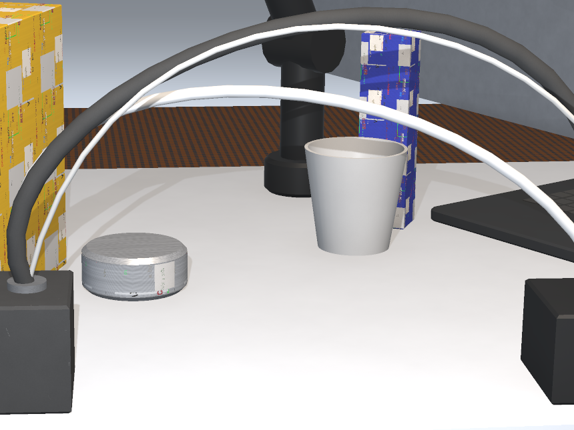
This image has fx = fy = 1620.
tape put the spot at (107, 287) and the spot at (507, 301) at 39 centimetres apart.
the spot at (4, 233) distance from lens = 149.5 centimetres
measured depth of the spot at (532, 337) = 137.1 centimetres
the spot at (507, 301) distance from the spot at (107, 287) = 39 centimetres
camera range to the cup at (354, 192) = 169.9 centimetres
